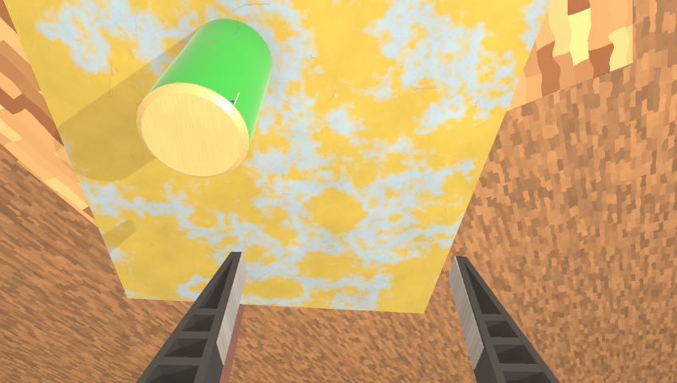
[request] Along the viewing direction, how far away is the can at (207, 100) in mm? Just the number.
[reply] 222
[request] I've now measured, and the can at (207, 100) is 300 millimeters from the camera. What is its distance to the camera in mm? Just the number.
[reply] 300
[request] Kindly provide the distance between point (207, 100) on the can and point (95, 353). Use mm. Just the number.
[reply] 3382
